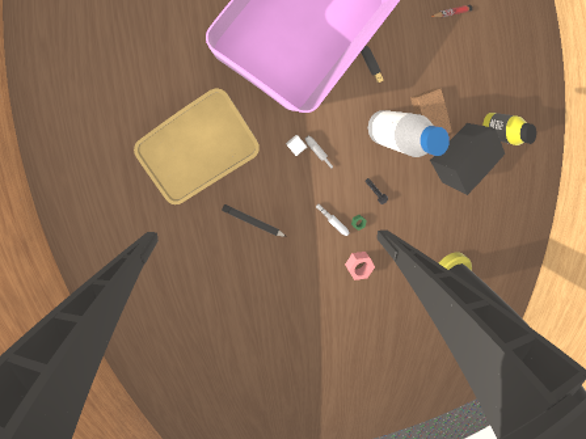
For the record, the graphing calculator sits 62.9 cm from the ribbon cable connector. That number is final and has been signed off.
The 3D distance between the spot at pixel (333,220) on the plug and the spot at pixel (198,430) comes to 66.6 cm.
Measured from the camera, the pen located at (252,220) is 41 cm away.
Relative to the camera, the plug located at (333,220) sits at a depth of 42.8 cm.
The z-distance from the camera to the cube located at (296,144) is 37.1 cm.
